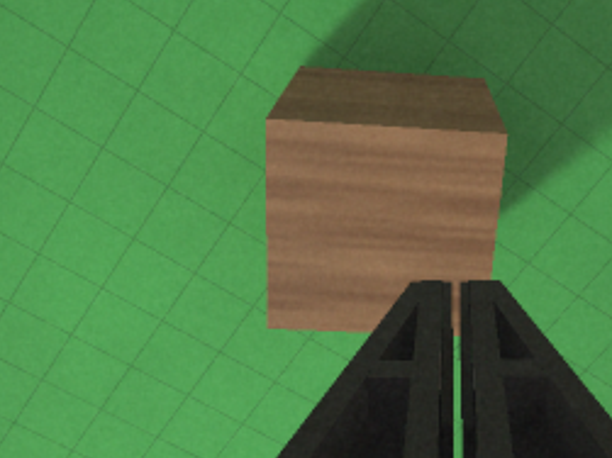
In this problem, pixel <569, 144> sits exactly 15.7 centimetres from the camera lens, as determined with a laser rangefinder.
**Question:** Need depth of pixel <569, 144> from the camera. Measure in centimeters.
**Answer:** 15.7 centimetres

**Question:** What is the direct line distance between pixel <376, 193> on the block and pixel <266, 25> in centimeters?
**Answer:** 5.3 centimetres

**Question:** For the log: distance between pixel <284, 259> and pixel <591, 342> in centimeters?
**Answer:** 9.3 centimetres

